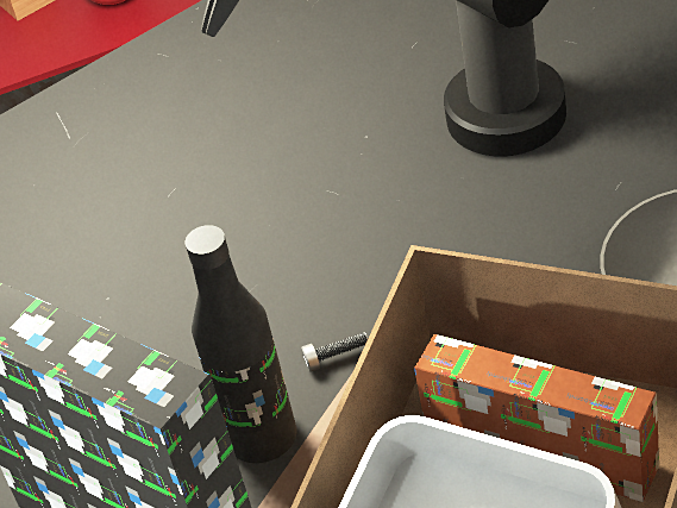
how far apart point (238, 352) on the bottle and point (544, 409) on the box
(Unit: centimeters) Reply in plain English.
24 cm or so.
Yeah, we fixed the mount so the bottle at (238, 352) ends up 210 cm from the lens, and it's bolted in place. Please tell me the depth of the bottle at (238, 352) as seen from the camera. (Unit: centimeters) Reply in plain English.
From what you told me, 210 cm.
